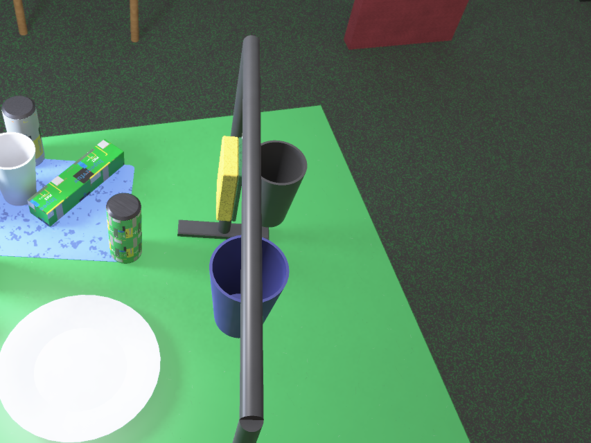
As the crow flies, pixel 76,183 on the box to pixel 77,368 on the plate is 328 millimetres.
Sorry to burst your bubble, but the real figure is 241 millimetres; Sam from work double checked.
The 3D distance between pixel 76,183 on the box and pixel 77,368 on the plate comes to 241 millimetres.
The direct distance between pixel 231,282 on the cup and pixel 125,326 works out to 280 millimetres.
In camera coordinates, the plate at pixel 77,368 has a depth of 781 millimetres.
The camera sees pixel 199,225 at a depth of 909 millimetres.
